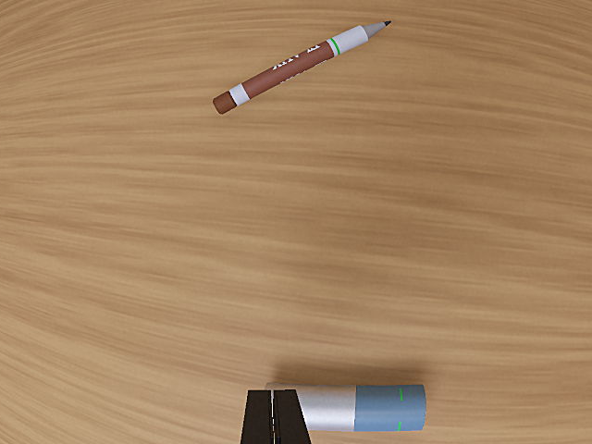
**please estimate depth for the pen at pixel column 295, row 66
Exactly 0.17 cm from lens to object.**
About 0.174 m, going by the photo. Is 0.17 cm a typo?

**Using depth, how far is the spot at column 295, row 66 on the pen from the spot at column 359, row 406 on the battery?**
0.158 m

